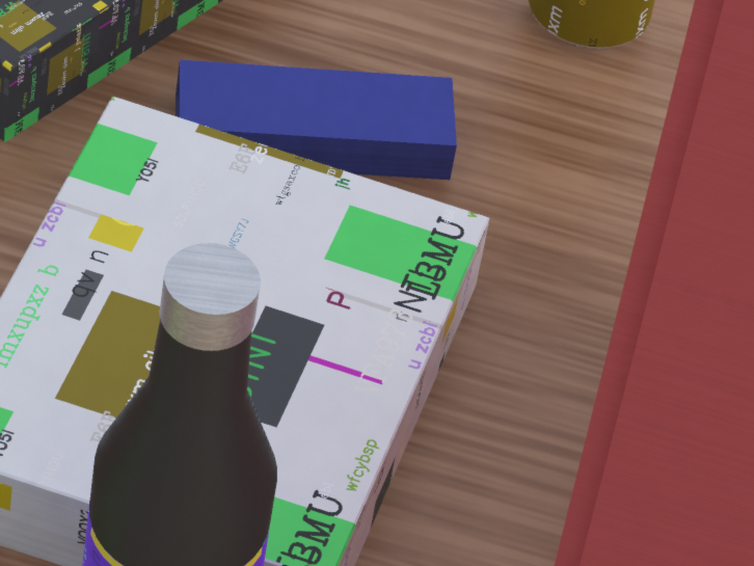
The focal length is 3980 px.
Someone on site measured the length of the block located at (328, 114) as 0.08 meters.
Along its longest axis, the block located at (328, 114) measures 0.08 meters.
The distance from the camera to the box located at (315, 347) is 1.06 meters.
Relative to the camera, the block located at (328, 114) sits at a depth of 1.14 meters.
